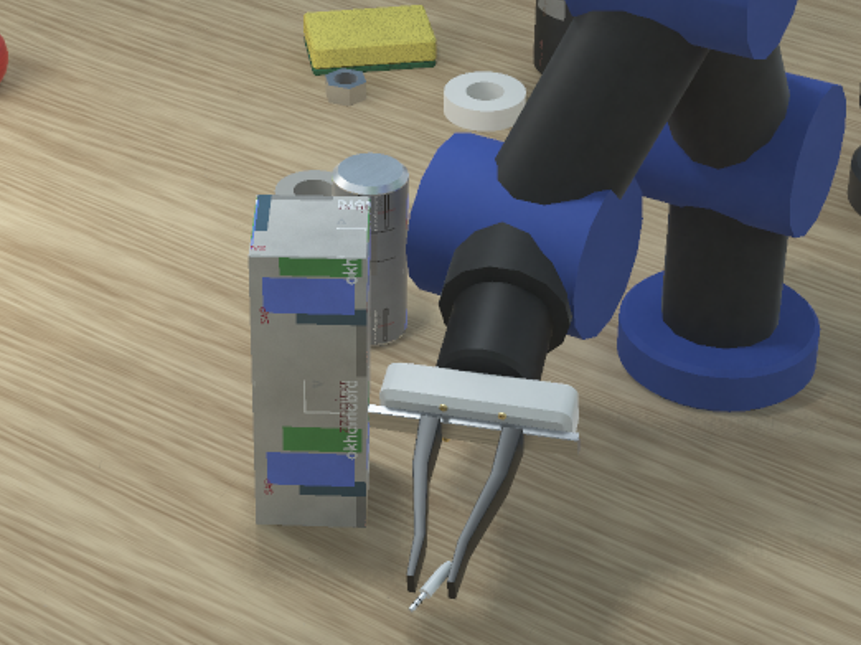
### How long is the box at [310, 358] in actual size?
close to 0.22 metres

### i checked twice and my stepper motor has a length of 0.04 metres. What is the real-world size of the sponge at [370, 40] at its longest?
Probably 0.11 metres.

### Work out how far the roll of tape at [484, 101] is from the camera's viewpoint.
I'd say 1.91 metres.

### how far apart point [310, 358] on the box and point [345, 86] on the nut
0.56 metres

